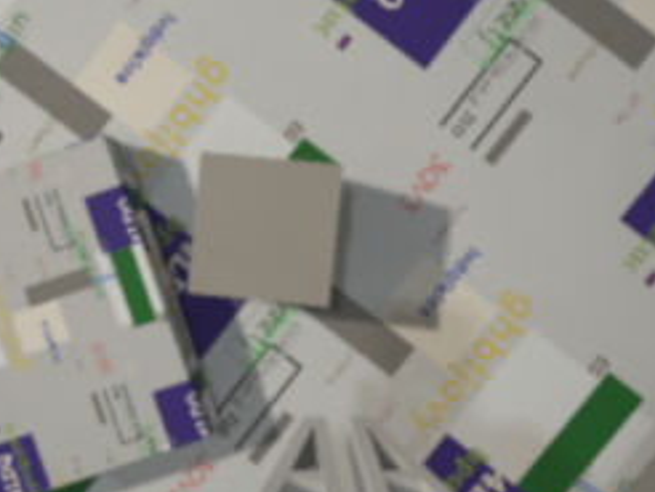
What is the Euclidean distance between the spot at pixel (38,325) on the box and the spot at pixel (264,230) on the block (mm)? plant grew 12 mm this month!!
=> 106
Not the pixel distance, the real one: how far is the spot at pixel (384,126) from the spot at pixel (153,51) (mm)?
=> 110
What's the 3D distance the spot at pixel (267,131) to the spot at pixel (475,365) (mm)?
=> 142
